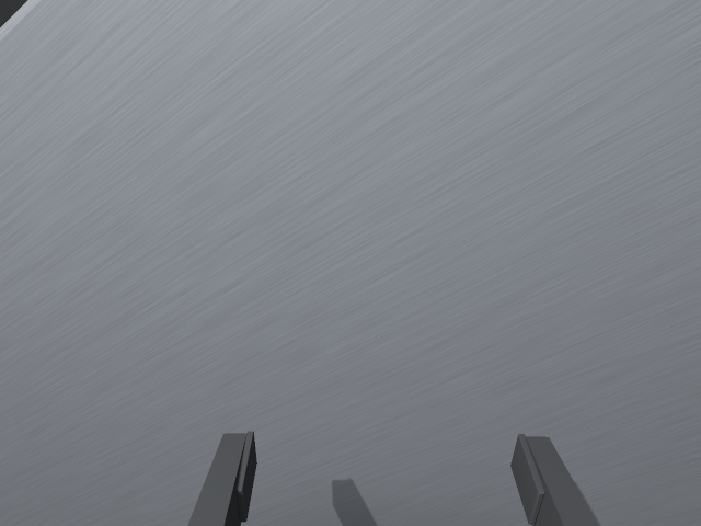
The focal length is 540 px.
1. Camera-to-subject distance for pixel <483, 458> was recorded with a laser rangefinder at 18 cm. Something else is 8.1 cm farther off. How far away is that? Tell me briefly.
That would be 26.1 cm.
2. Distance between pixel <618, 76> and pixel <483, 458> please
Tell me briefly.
Straight line: 12.5 cm.
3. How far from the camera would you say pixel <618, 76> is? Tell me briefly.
The depth is 11.2 cm.
